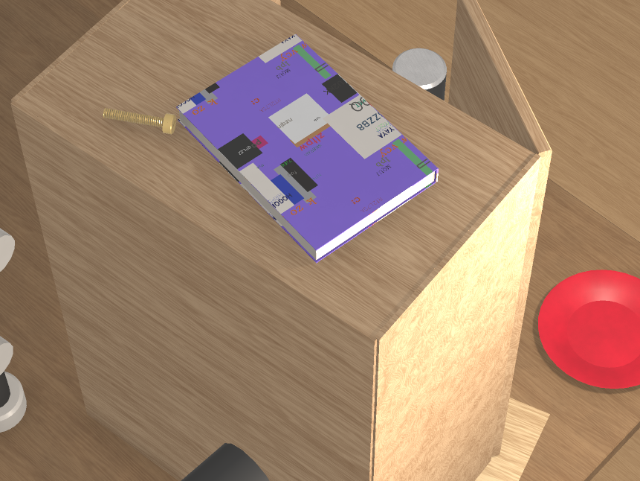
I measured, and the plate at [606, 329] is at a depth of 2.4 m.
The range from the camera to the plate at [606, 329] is 2.4 m.
